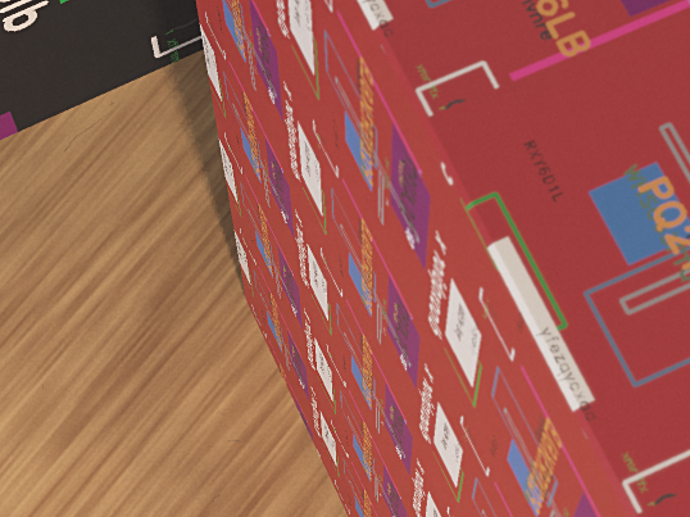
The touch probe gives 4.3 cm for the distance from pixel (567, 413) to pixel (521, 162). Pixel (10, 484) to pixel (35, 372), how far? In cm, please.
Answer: 4.4
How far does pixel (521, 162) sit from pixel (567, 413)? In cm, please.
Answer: 4.3
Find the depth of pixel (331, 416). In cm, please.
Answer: 64.1
